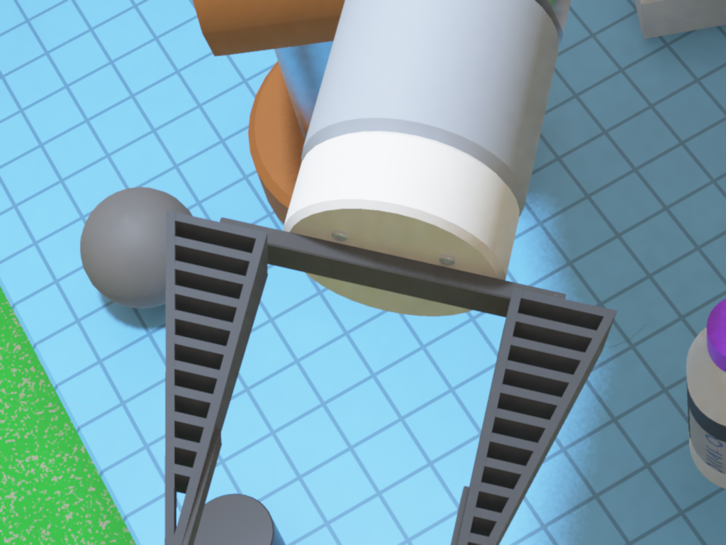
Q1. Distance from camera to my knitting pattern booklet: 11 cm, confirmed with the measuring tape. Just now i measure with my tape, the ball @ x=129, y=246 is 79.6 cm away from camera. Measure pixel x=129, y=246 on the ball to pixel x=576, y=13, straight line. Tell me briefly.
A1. Straight line: 24.1 cm.

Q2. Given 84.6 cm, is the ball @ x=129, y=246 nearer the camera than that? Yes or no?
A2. Yes.

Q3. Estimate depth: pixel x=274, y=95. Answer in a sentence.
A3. The depth is 84.5 cm.

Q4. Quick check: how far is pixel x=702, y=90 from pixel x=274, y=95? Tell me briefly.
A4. 19.1 cm

